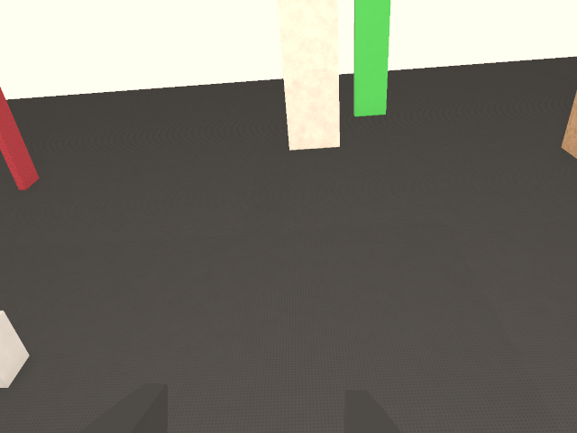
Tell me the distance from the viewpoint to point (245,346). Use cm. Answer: 135 centimeters.
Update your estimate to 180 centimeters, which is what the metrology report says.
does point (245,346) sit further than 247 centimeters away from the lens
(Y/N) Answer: N.
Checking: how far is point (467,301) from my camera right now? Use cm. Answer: 192 centimeters.
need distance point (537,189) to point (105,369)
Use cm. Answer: 267 centimeters.
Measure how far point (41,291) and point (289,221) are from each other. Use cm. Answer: 141 centimeters.
